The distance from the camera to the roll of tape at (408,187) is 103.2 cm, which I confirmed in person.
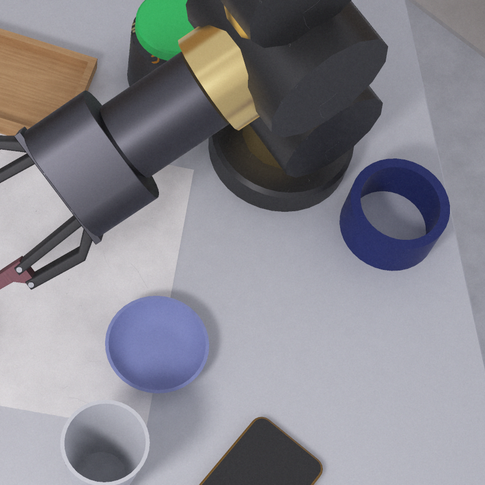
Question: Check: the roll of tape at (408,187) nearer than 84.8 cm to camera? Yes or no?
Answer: No.

